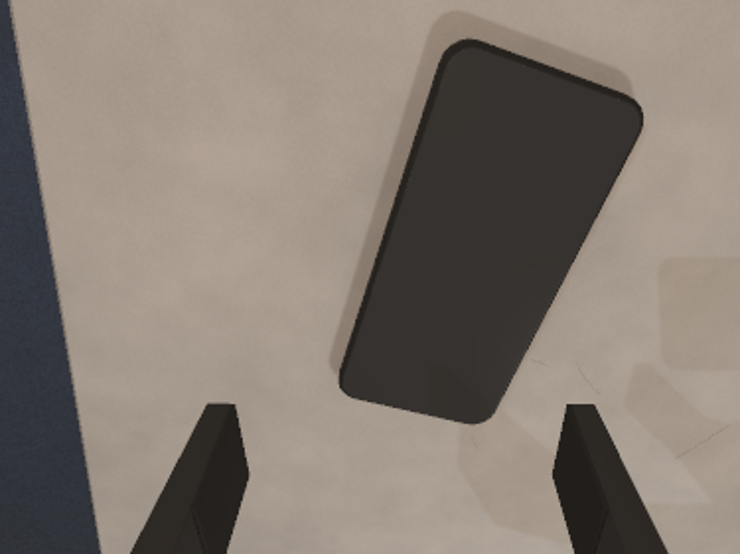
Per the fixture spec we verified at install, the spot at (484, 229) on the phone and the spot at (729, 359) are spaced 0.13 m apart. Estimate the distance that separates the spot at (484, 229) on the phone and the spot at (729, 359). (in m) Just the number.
0.13
